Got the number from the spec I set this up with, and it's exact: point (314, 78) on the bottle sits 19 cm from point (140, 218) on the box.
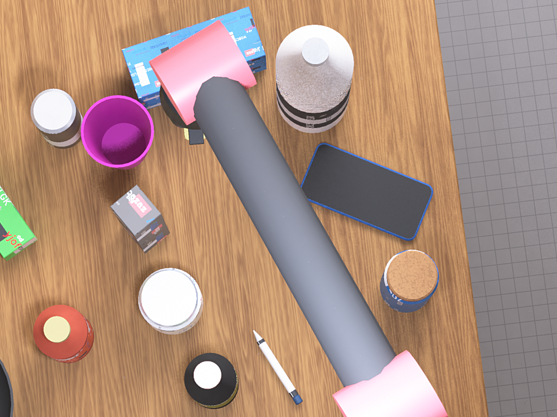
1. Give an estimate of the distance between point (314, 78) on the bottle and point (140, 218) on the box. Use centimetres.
19 cm.
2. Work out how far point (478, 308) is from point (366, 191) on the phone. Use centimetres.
Roughly 53 cm.
